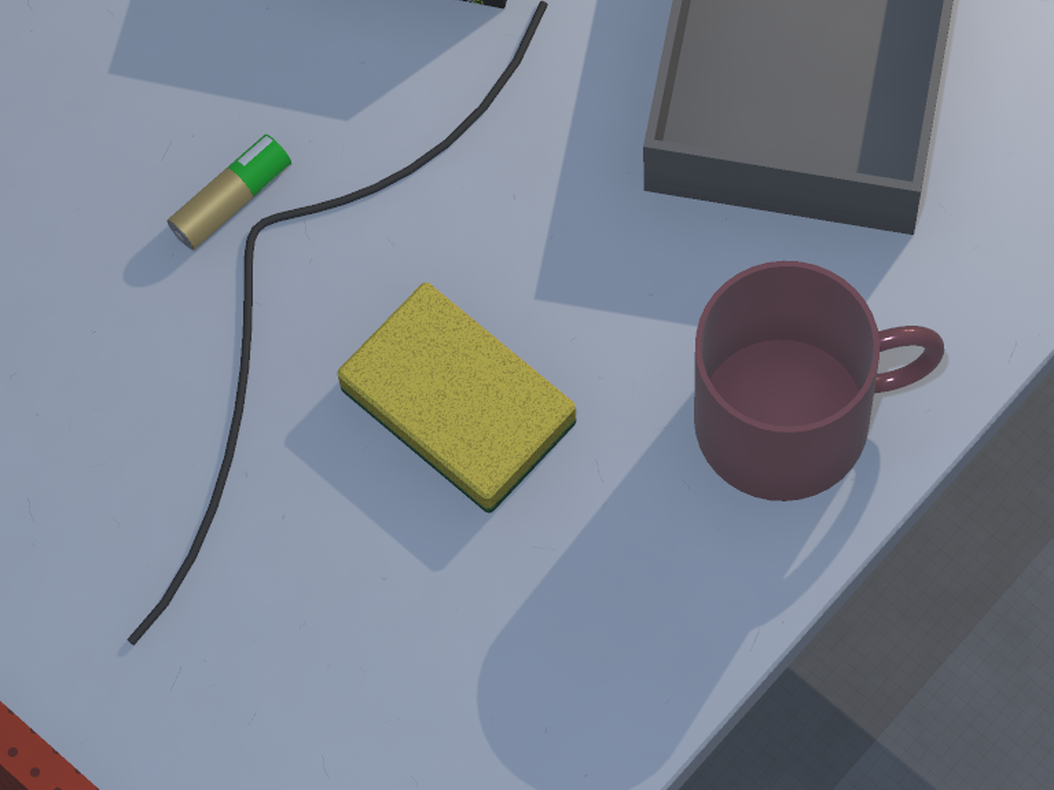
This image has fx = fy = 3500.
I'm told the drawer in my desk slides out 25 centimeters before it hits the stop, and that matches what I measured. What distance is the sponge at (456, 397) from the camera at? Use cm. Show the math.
True size ≈ 7.1 cm
Edge pixels: (411, 450), (501, 343)
Apparent size = √((501 - 411)² + (450 - 343)²) = 140 px
Depth = focal length · true size / apparent size = 3500 · 7.1 / 140 = 177.5 cm
